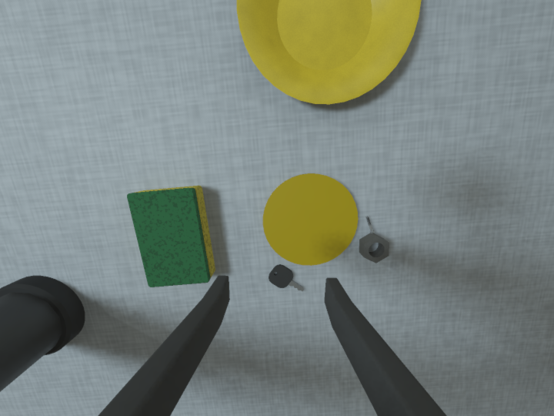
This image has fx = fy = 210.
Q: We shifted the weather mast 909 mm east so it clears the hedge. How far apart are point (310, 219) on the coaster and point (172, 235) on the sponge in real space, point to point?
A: 136 mm
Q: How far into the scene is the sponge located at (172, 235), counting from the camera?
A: 203 mm
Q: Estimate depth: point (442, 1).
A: 185 mm
